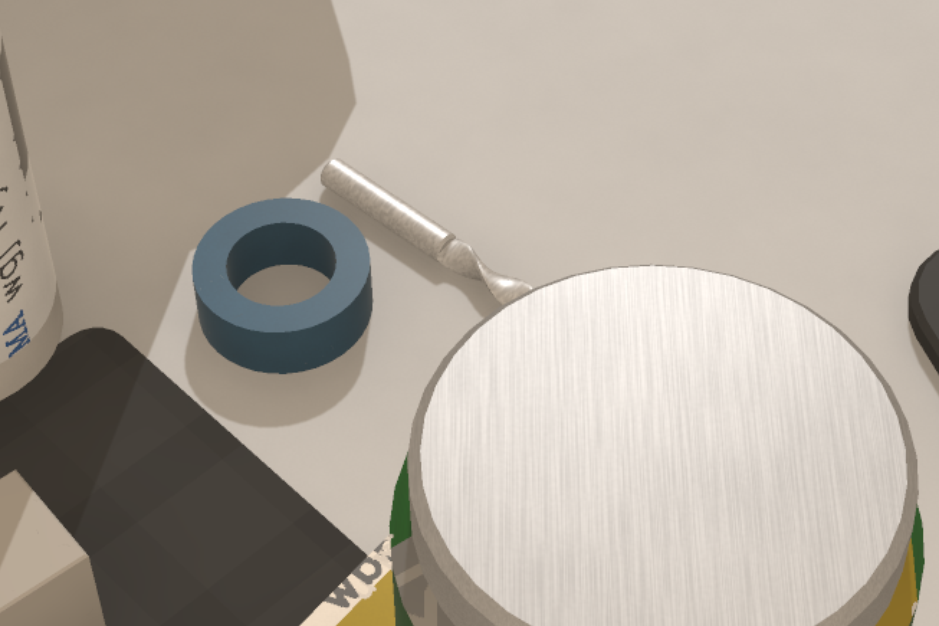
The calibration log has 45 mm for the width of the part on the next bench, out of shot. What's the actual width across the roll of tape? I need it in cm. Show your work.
Depth: about 64.8 cm
Opposite edges: (196, 295), (370, 276)
Size in the image = sqrt((370 - 196)^2 + (295 - 276)^2) = 175 px
Focal length: about 2240 px
Physical size = depth * size in the image / focal length = 64.8 * 175 / 2240 = 5.1 cm
